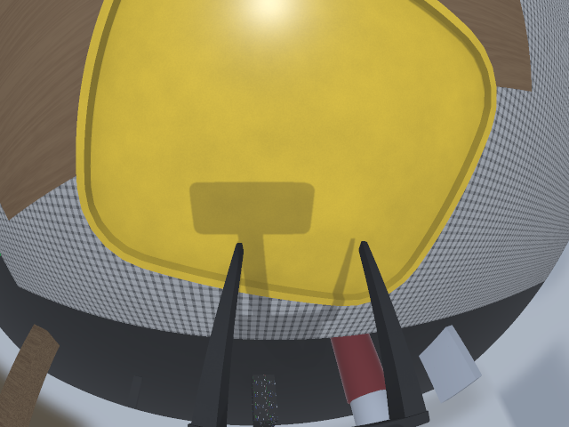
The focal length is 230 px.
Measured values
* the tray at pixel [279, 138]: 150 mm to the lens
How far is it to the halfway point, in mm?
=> 75 mm
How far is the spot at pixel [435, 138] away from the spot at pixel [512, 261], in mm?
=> ~355 mm
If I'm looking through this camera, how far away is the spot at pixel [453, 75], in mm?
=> ~131 mm
